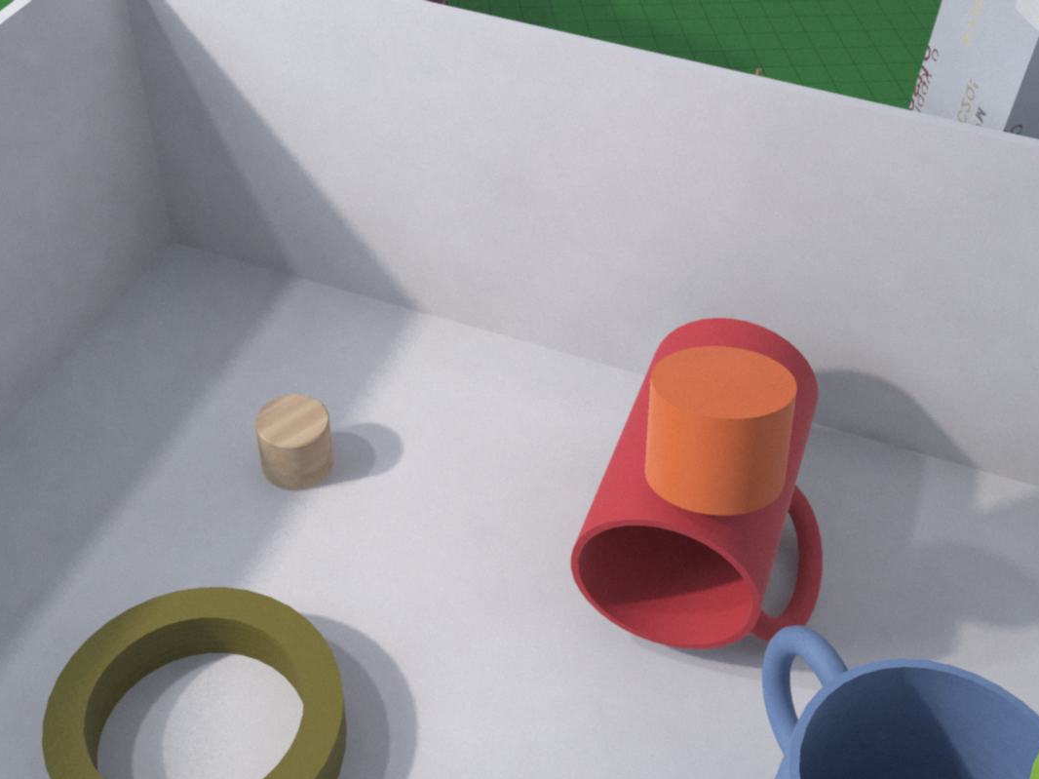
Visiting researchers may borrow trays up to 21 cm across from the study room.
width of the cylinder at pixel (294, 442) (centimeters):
3
